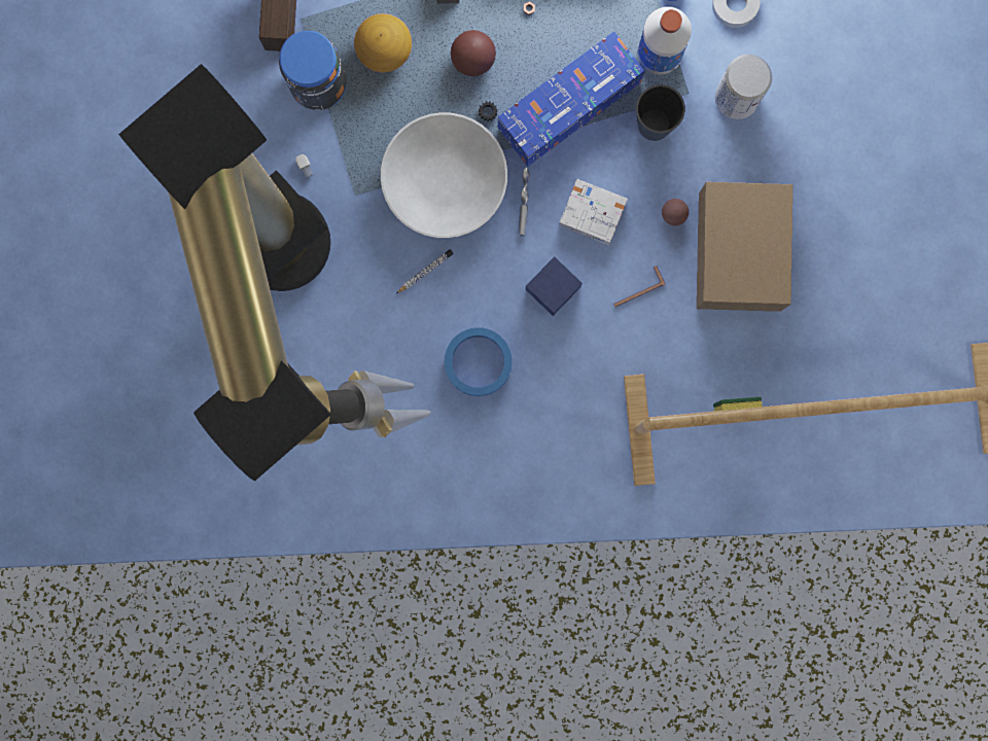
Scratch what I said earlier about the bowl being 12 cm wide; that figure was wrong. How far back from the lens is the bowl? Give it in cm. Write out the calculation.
Physical size ≈ 18.2 cm
Opposite edges: (381, 174), (506, 174)
Size in pixels = 506 - 381 = 125 px
Focal length ≈ 1640 px
Depth = focal length · physical size / size in pixels = 1640 · 18.2 / 125 = 238.8 cm
